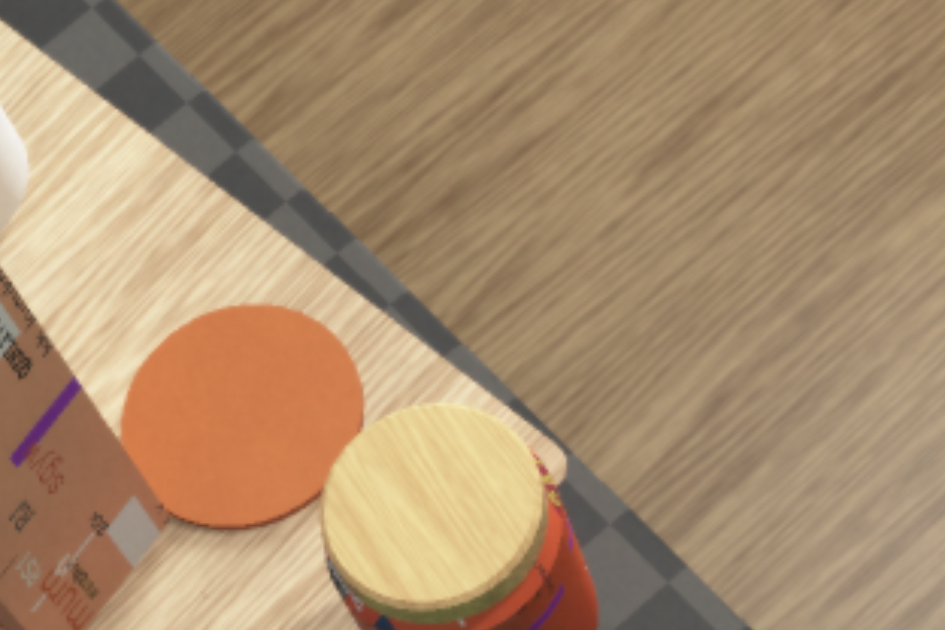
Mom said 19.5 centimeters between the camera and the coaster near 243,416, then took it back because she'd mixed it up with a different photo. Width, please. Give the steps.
Depth ~ 105.2 cm
Edges: (149, 479), (345, 348)
Size in pixels = sqrt((345 - 149)**2 + (479 - 348)**2) = 236 px
Focal length ~ 3030 px
Actual size = depth * size in pixels / focal length = 105.2 * 236 / 3030 = 8.2 cm
